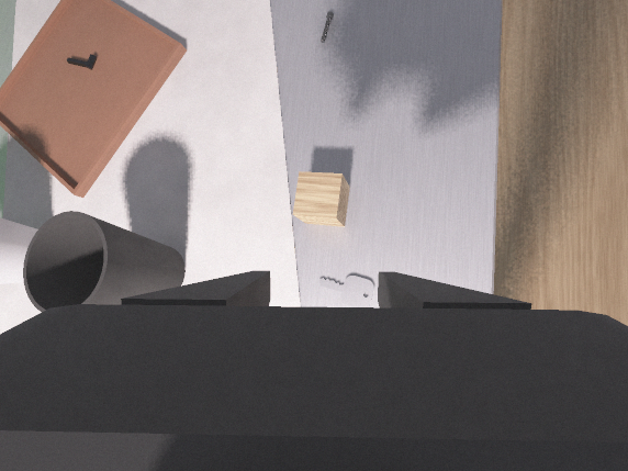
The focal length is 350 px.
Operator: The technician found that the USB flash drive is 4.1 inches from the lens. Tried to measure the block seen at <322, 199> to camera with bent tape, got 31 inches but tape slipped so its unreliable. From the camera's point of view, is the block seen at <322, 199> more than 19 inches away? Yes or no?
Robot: No
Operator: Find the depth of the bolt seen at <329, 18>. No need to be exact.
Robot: 13 inches
